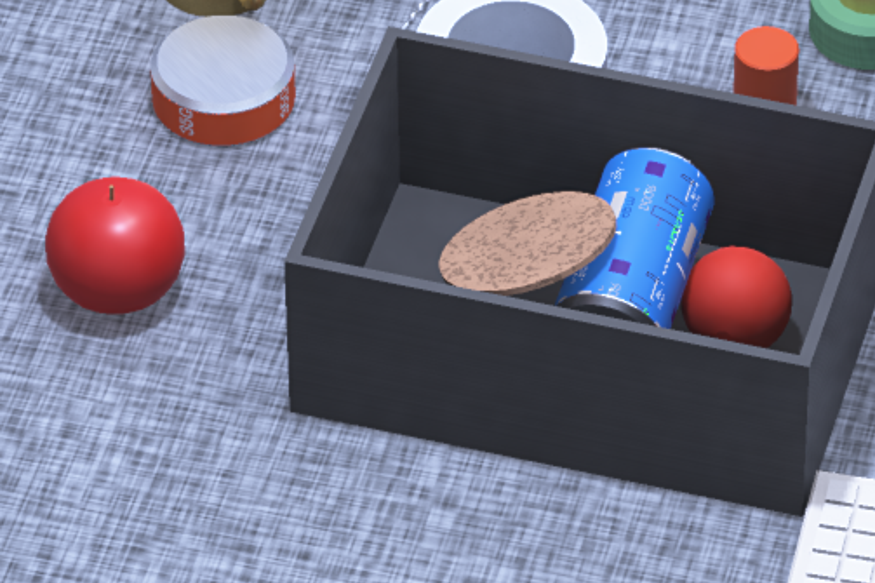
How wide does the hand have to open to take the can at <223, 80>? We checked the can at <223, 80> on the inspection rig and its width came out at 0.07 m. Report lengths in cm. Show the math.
Actual span = 7.0 cm (as stated)
So the width is 7.0 cm.
